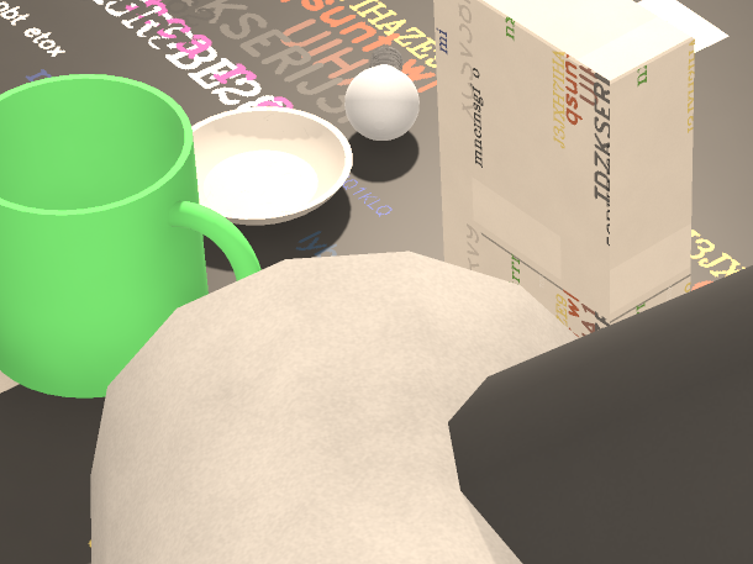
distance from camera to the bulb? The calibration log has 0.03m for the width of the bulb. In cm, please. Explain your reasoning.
Actual size = 3.0 cm (as stated)
Endpoints: (346, 111), (411, 82)
Size in the image = √((411 - 346)² + (111 - 82)²) = 71 px
Focal length ≈ 3460 px
Distance = focal length · actual size / size in the image = 3460 · 3.0 / 71 = 146.2 cm
